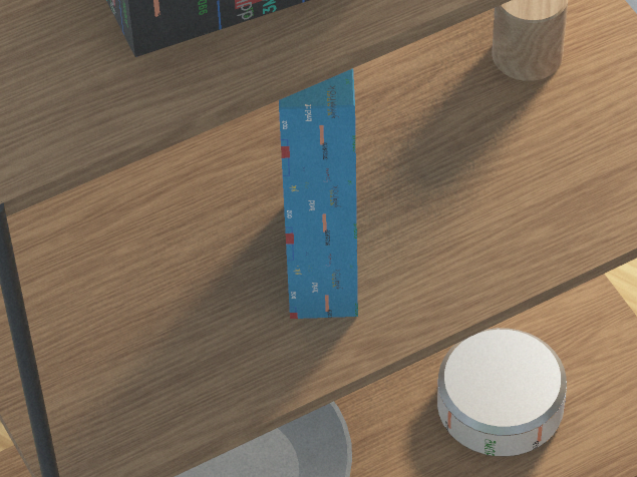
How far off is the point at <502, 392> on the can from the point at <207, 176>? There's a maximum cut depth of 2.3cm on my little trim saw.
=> 29.5cm
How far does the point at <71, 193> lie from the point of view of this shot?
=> 141cm
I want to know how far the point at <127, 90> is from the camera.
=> 110.3cm
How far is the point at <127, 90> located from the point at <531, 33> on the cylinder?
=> 38.3cm
